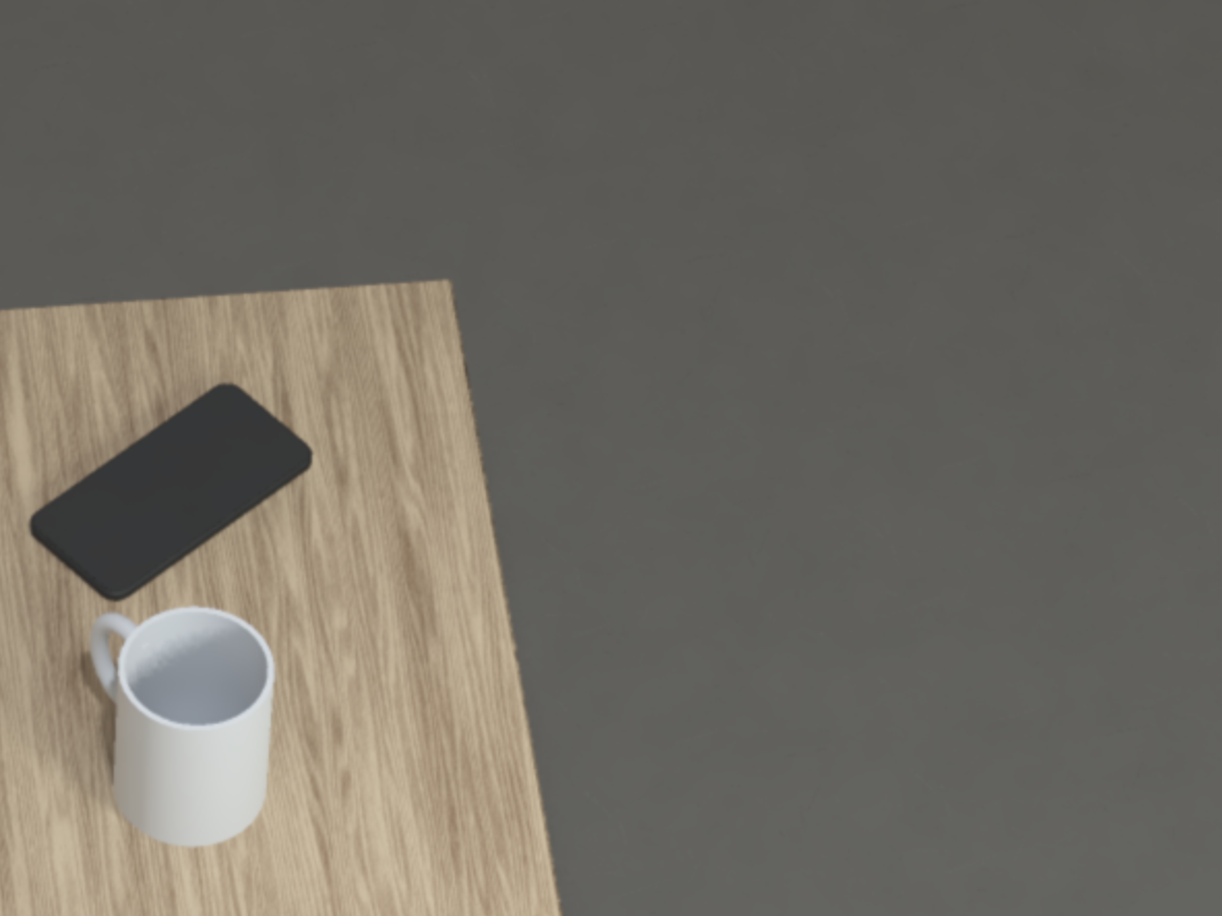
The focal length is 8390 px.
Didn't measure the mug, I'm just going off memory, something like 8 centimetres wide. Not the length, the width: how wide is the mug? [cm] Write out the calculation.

Distance ≈ 429.4 cm
Endpoints: (116, 731), (268, 722)
Size in pixels = sqrt((268 - 116)^2 + (731 - 722)^2) = 152 px
Real size = distance * size in pixels / focal length = 429.4 * 152 / 8390 = 7.8 cm
